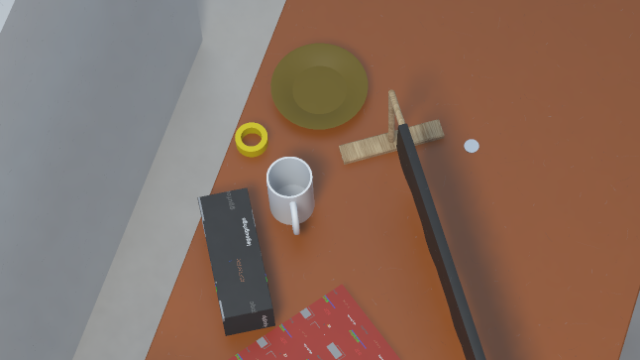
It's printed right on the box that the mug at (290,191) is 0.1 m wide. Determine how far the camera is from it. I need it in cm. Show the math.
Physical size = 10.0 cm (your figure)
Edges: (269, 197), (313, 194)
Apparent size = √((313 - 269)² + (197 - 194)²) = 44 px
Focal length ≈ 2110 px
Depth = focal length × physical size / apparent size = 2110 × 10.0 / 44 = 479.5 cm
